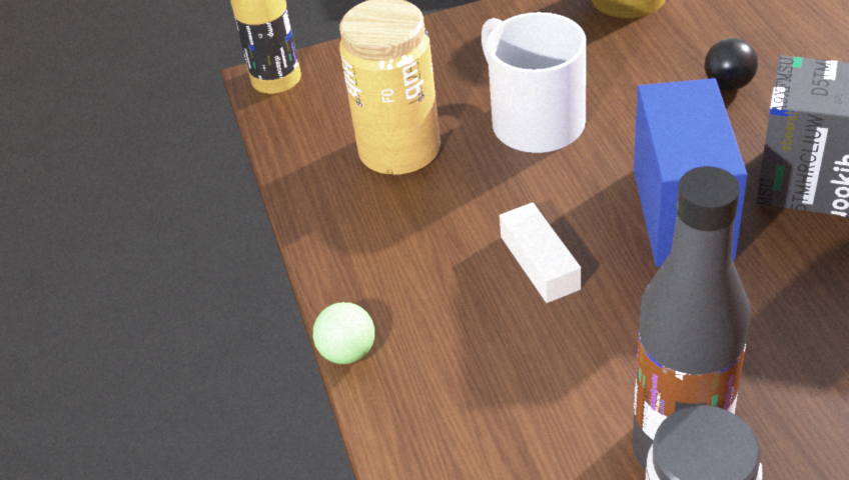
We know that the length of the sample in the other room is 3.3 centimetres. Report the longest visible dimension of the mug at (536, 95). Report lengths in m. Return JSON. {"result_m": 0.112}
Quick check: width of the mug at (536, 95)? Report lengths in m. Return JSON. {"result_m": 0.075}
